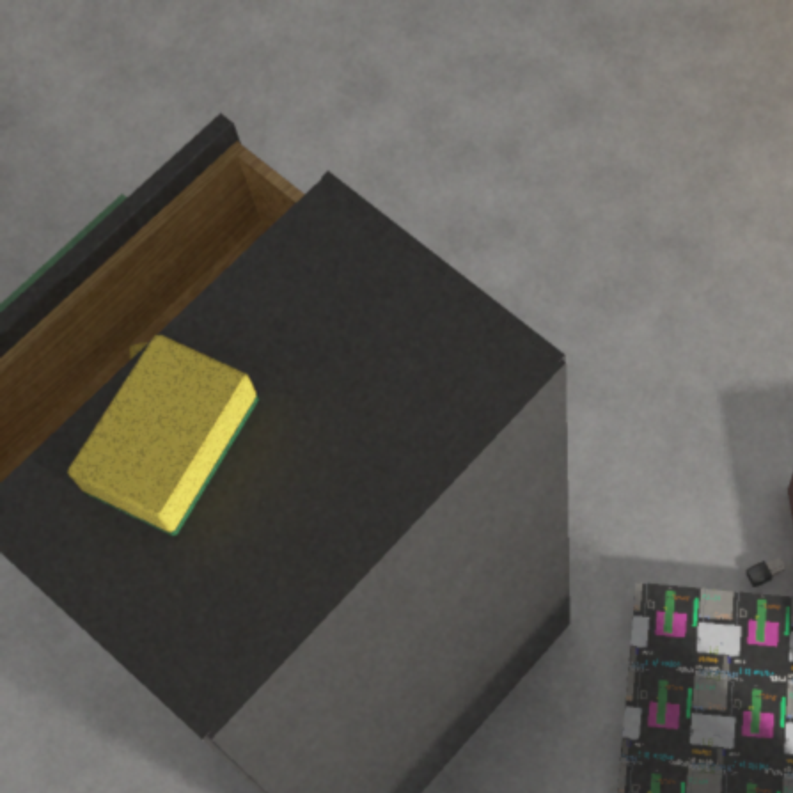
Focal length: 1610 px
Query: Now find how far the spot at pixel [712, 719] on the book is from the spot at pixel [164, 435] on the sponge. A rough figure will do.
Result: 67 centimeters.
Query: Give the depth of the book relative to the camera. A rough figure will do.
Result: 140 centimeters.
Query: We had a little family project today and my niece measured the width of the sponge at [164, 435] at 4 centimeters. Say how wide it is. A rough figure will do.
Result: 4 centimeters.
